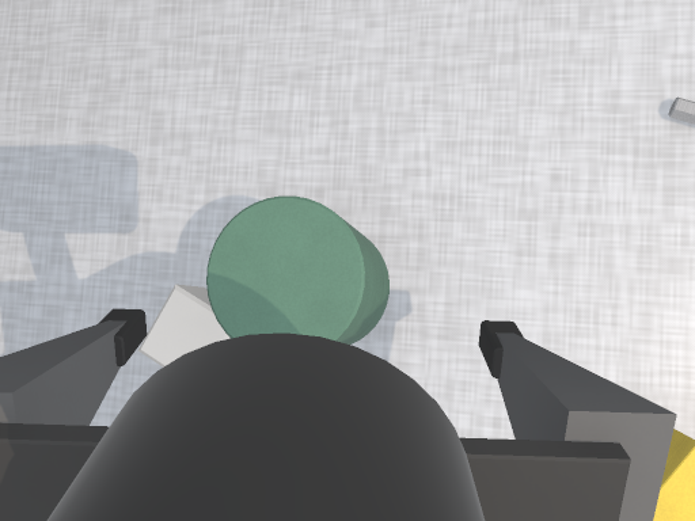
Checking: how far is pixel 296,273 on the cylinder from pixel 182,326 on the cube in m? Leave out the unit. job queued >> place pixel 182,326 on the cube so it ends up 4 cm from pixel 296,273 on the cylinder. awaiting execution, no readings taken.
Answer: 0.067
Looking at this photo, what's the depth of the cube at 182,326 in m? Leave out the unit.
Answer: 0.234
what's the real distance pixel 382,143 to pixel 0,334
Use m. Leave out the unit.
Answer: 0.193
